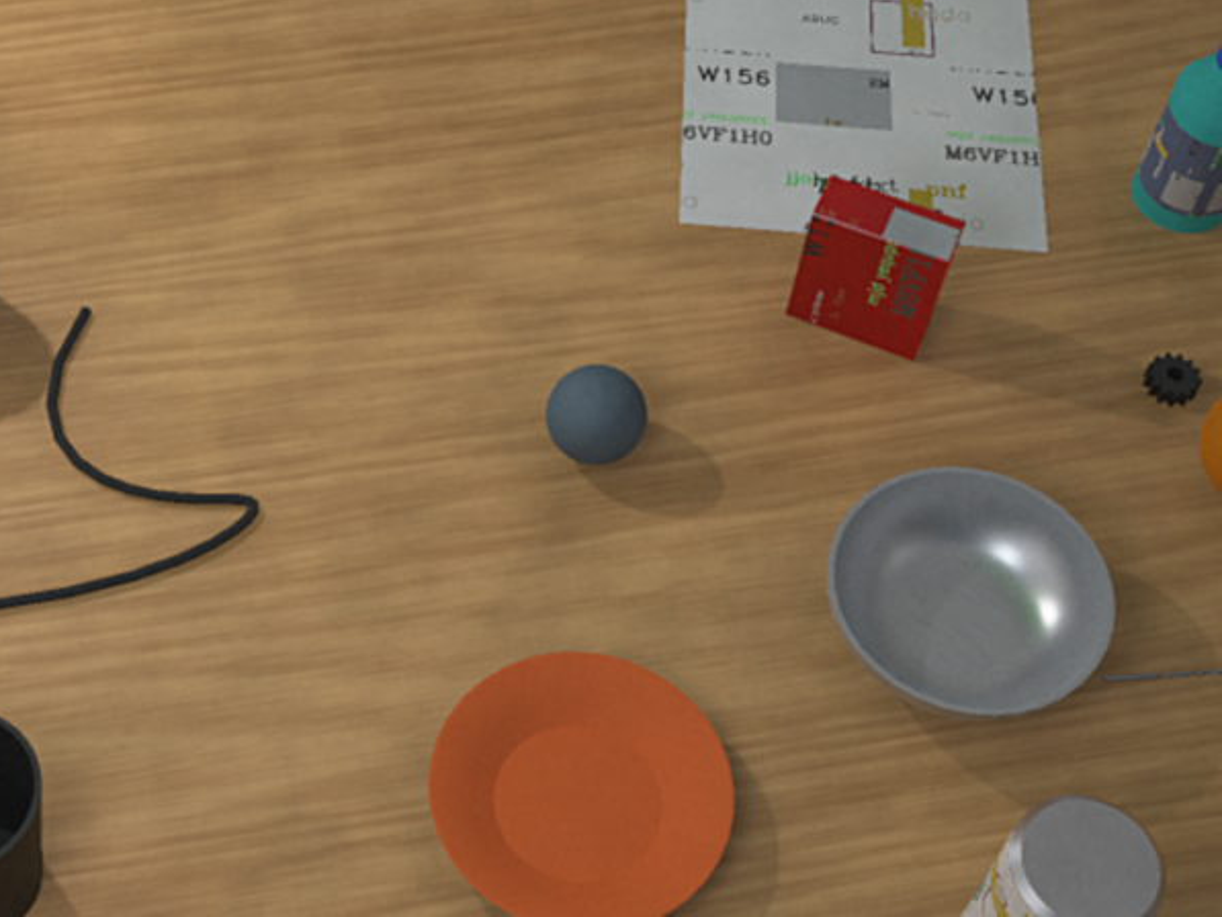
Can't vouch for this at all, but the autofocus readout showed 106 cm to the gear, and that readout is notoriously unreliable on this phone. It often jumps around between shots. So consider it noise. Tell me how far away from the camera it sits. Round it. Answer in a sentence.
The gear sits 121 cm from the camera.

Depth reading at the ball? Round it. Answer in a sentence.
The ball has a depth from the camera of 116 cm.

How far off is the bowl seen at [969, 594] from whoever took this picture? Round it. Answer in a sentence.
The z-distance from the camera to the bowl seen at [969, 594] is 115 cm.

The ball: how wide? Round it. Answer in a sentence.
In reality, the ball is 5 cm wide.

